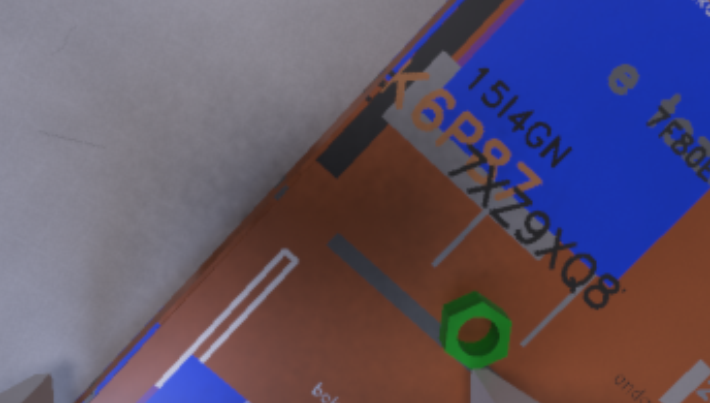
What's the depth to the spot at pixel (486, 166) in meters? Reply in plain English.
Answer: About 0.161 m from the camera.
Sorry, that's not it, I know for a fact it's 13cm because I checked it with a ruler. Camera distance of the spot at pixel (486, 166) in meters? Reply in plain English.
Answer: The stated value is 0.13 m.
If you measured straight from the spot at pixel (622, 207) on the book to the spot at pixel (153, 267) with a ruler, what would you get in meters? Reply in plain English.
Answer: I get 0.082 m.
